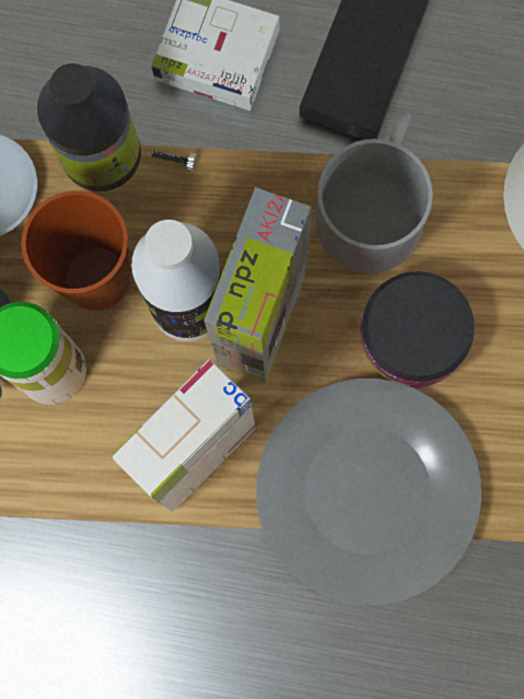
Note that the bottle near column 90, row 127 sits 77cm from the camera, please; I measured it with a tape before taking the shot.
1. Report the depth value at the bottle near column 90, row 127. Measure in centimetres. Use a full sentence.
The distance from the camera to the bottle near column 90, row 127 is 77cm.
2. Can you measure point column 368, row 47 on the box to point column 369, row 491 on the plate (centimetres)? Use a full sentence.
The 3D distance between point column 368, row 47 on the box and point column 369, row 491 on the plate comes to 29cm.
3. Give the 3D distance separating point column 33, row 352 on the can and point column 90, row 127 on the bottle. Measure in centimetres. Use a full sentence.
A straight line from point column 33, row 352 on the can to point column 90, row 127 on the bottle would be 14cm long.
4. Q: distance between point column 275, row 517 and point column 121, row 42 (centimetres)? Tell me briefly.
Point column 275, row 517 and point column 121, row 42 are 33cm apart.
